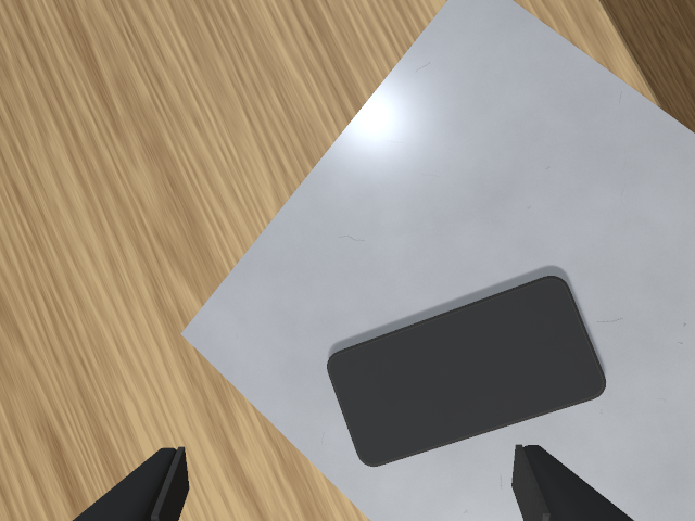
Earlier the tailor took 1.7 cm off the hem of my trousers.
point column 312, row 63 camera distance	39 cm
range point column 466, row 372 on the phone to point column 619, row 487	10 cm
